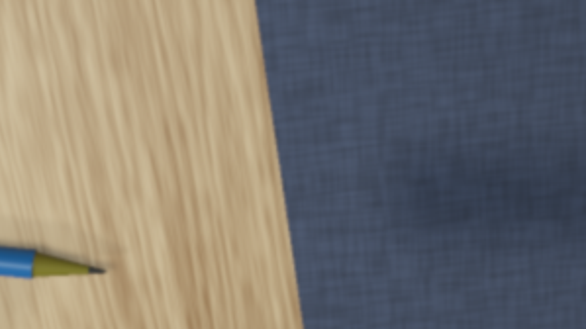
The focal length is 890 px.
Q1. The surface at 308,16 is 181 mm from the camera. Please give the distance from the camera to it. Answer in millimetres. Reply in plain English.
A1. It's 181 mm away.

